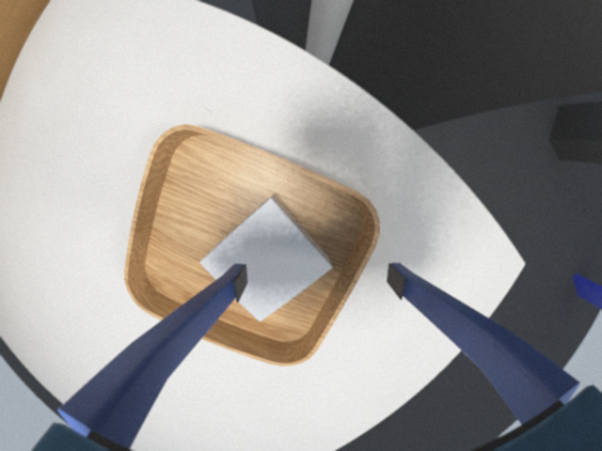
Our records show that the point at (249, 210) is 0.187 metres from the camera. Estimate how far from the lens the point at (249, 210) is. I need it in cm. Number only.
18.7

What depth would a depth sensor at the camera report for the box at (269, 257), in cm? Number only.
17.1

